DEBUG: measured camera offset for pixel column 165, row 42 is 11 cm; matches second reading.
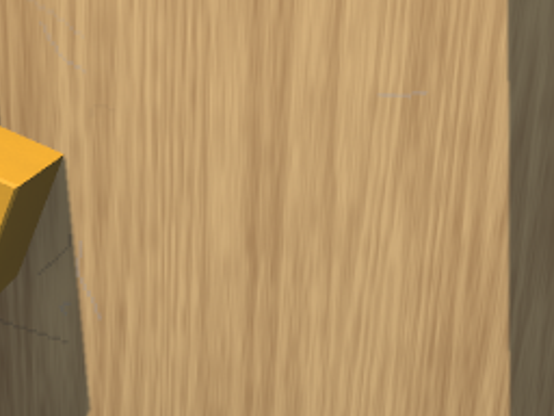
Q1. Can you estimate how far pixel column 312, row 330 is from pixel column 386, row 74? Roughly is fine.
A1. 4 cm.

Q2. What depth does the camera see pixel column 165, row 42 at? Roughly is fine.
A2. 11 cm.

